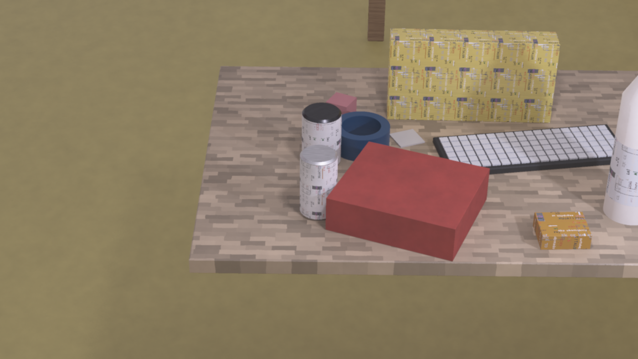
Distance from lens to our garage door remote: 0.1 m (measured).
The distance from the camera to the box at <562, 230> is 2 m.
